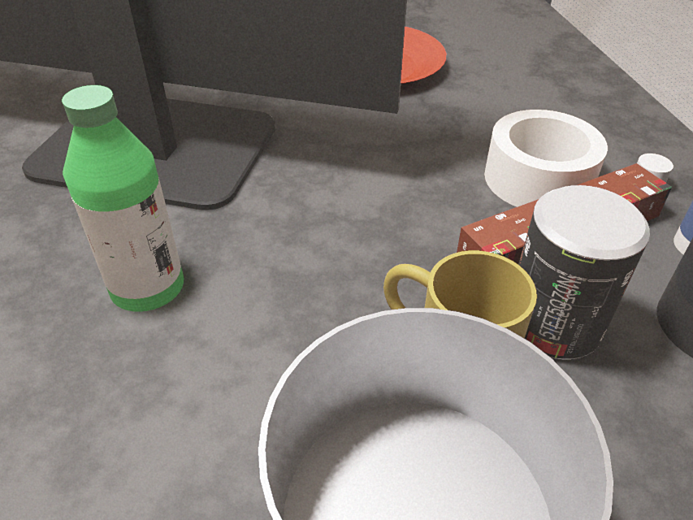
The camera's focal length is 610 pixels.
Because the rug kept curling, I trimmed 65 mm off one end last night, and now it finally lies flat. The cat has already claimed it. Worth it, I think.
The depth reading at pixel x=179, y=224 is 560 mm.
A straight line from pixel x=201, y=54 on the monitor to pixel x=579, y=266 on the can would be 375 mm long.
